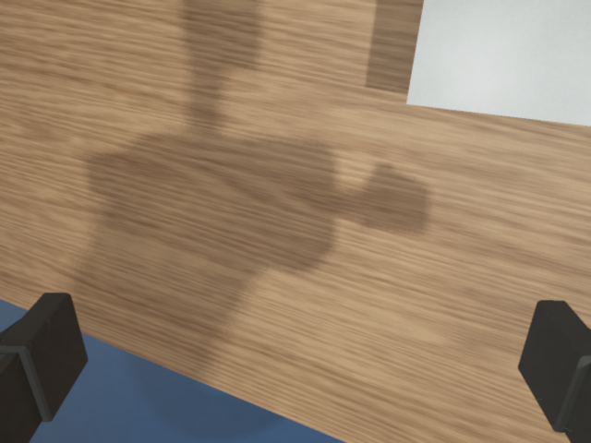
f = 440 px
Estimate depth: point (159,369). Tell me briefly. The camera depth at point (159,369) is 165.5 centimeters.
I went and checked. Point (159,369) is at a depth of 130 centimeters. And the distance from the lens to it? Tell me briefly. The distance from the camera to point (159,369) is 130 centimeters.
